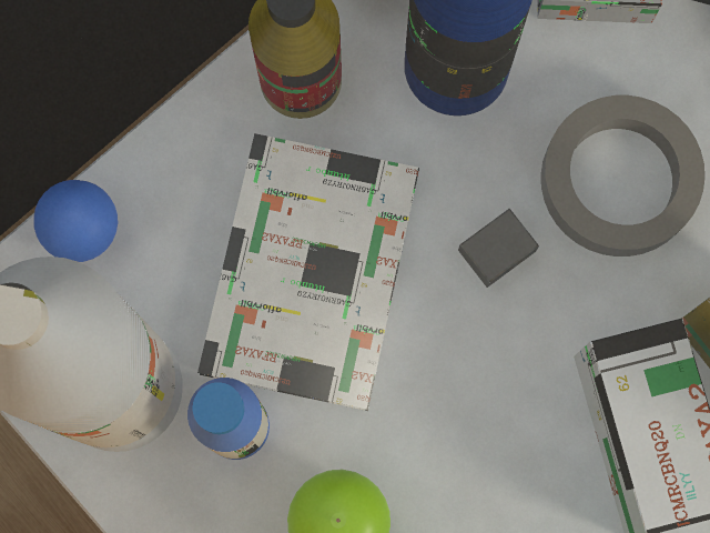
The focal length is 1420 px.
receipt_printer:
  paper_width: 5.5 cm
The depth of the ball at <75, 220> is 94.5 cm.
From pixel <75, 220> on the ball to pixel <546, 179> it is 32.2 cm.
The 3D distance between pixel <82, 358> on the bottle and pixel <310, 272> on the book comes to 28.5 cm.
